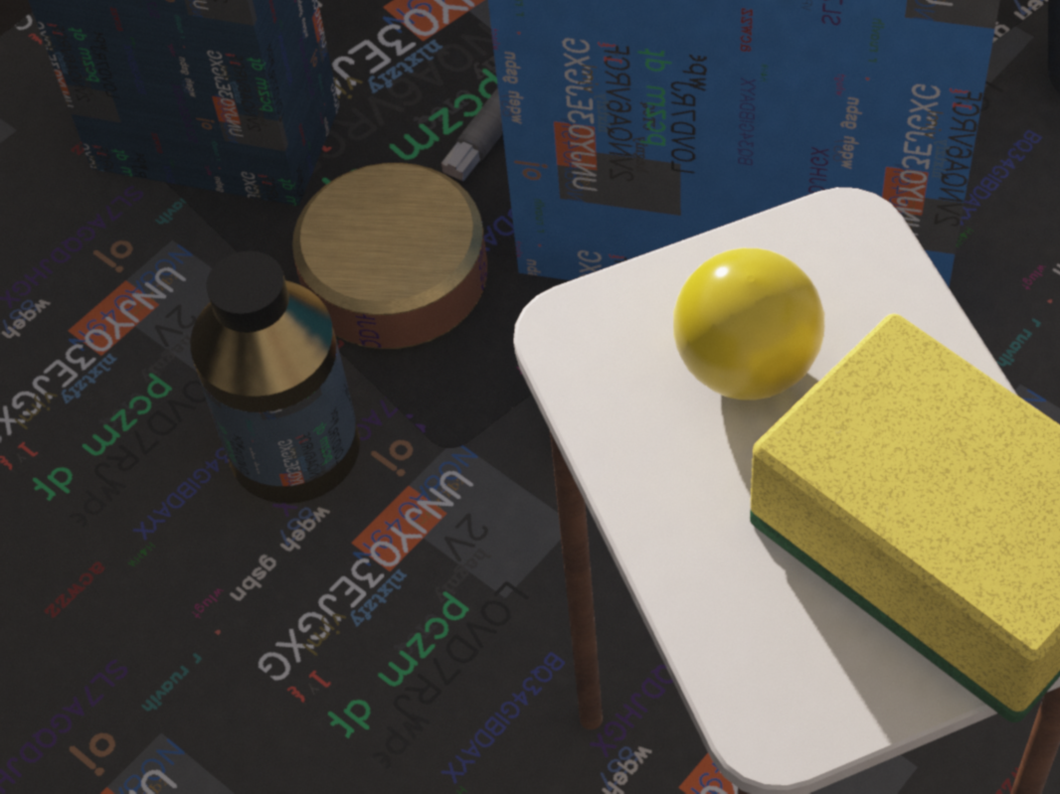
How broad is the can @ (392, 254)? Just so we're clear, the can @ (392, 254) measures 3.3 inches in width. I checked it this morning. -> 3.3 inches.
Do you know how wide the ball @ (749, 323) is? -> 1.7 inches.
